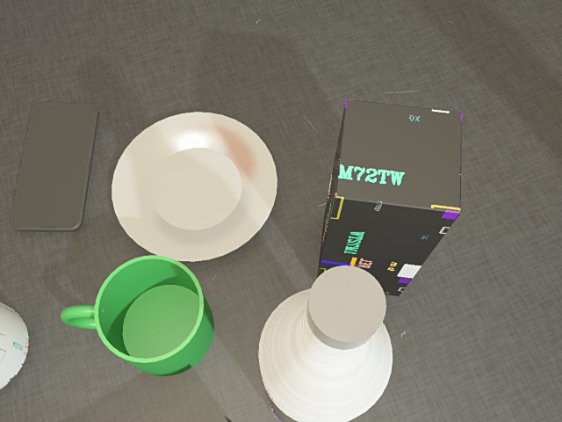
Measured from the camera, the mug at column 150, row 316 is 52.1 cm away.
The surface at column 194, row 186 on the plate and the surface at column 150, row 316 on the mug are 13.2 cm apart.
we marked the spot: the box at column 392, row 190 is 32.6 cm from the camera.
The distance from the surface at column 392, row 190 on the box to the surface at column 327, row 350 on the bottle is 12.9 cm.
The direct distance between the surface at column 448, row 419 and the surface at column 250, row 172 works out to 26.1 cm.
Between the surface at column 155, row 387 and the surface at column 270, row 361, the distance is 20.5 cm.
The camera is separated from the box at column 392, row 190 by 32.6 cm.
